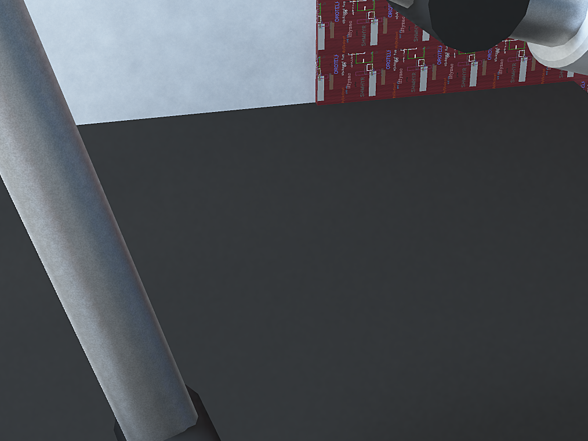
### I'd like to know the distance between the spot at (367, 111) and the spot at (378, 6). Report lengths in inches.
Approx. 4.8 inches.

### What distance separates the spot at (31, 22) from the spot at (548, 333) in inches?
Approx. 23 inches.

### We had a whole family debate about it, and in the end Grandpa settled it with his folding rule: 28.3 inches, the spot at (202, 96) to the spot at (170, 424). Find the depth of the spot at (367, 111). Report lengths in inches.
Approx. 49.5 inches.

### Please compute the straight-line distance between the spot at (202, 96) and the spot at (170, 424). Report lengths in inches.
28.3 inches.

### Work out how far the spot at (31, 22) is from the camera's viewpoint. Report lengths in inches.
Approx. 18.2 inches.

